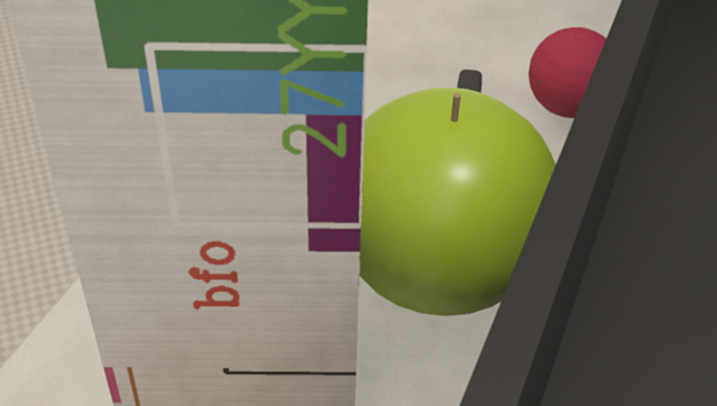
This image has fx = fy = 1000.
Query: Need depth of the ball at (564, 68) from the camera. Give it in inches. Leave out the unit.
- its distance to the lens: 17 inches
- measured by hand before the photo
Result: 17
